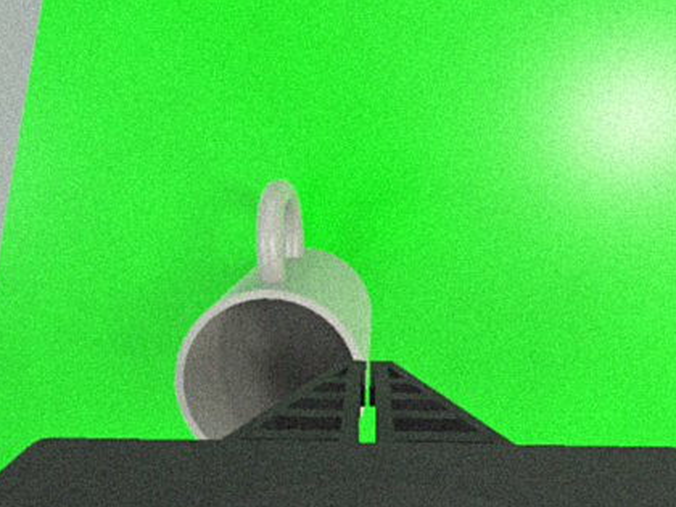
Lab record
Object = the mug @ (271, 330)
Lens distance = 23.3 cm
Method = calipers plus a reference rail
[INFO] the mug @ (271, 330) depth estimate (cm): 23.3
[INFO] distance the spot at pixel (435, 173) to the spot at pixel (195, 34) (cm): 10.2
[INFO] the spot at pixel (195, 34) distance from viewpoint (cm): 21.9
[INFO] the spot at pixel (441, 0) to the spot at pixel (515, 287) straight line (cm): 10.8
